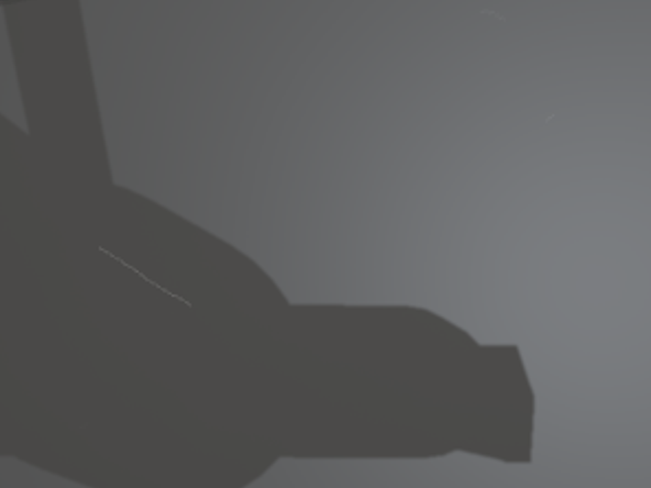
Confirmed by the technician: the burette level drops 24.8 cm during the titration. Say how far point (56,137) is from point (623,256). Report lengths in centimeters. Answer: 13.3
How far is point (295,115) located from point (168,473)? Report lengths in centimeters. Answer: 9.4
